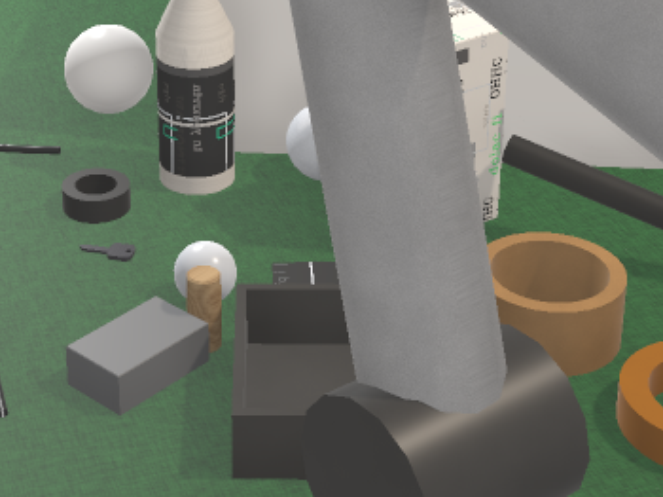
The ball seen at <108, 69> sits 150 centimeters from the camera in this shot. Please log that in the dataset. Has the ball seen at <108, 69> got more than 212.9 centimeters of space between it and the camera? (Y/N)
N
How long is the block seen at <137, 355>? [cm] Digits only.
9.7
